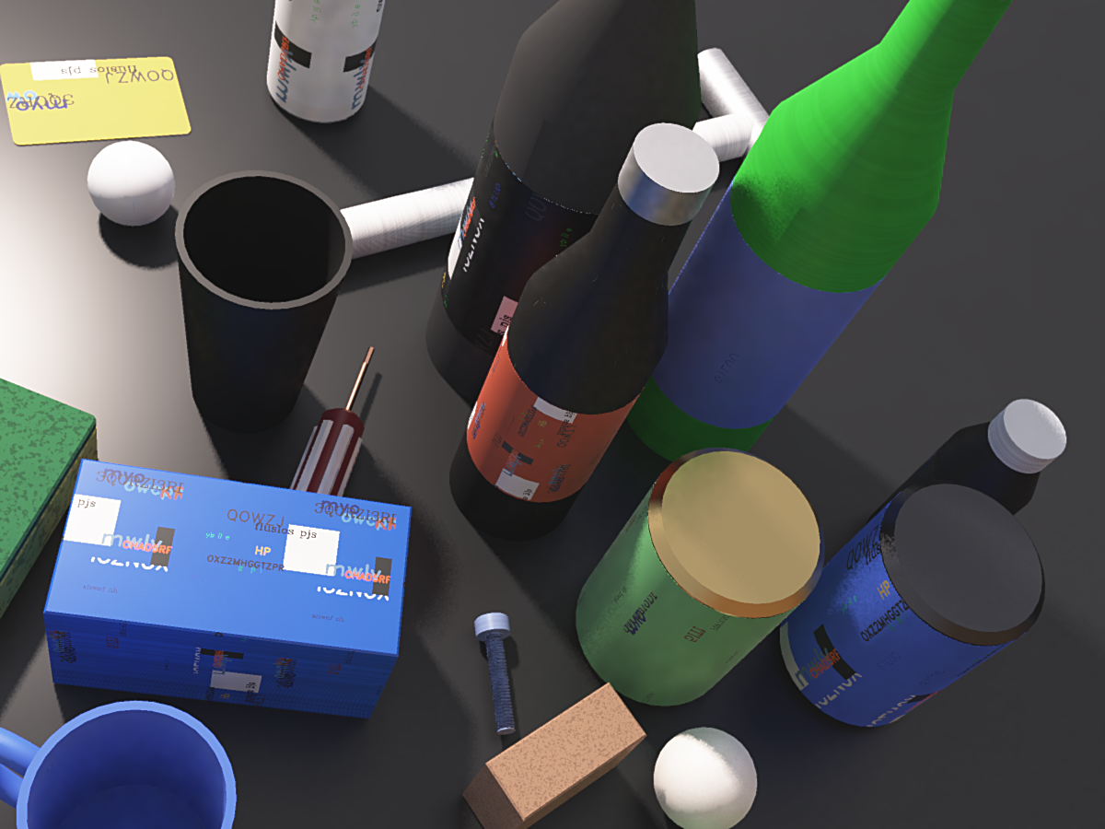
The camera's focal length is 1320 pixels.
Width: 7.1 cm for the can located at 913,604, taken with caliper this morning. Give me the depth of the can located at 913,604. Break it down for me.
Real size = 7.1 cm (your figure)
Edges: (848, 543), (970, 670)
Size in pixels = √((970 − 848)² + (670 − 543)²) = 176 px
Depth = focal length × real size / size in pixels = 1320 × 7.1 / 176 = 53.2 cm
